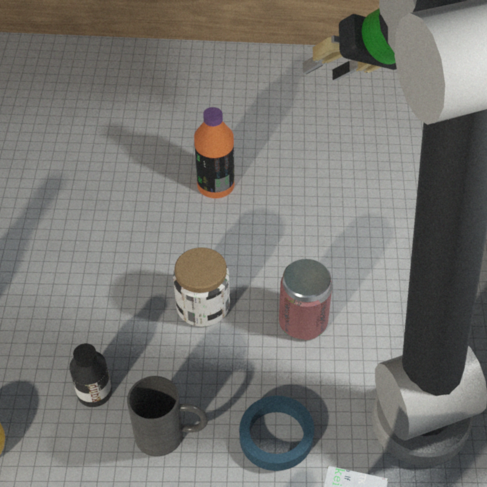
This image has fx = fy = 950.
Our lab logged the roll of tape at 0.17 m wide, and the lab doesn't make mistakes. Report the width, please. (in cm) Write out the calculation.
Real span = 17.0 cm (from the question)
There's nothing to calculate: the width is 17.0 cm.
